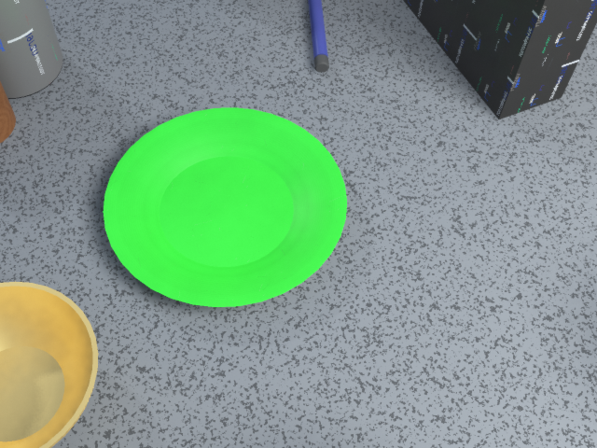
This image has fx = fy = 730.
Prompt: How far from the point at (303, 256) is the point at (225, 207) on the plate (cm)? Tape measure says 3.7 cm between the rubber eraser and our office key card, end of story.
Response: 7.2 centimeters

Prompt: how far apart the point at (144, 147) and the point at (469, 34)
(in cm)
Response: 26.5 centimeters

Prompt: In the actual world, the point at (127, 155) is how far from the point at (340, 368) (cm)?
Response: 21.6 centimeters

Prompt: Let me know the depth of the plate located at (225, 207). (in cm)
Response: 52 centimeters

